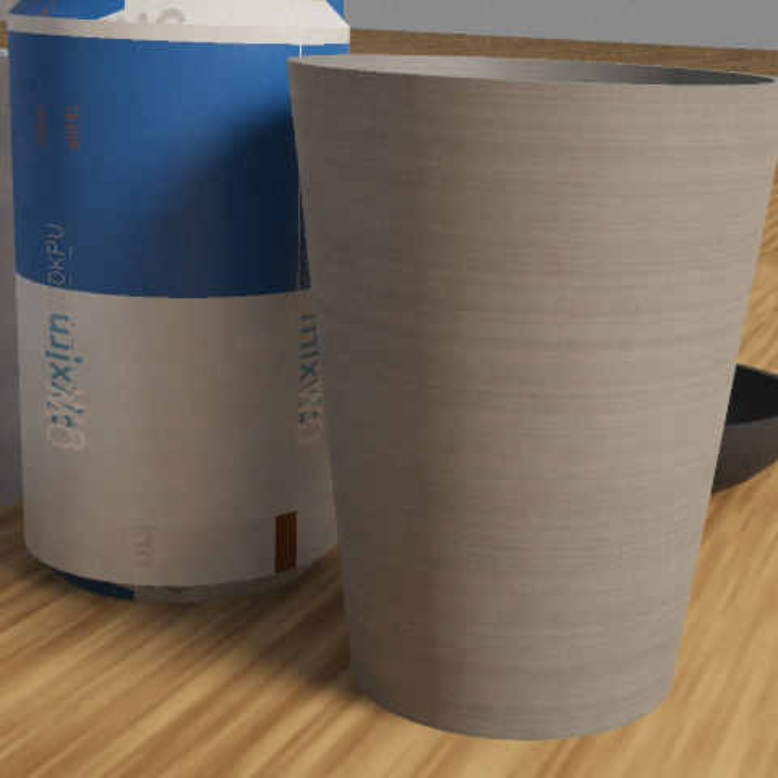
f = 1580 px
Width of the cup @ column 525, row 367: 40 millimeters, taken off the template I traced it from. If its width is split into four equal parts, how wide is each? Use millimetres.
10 millimeters

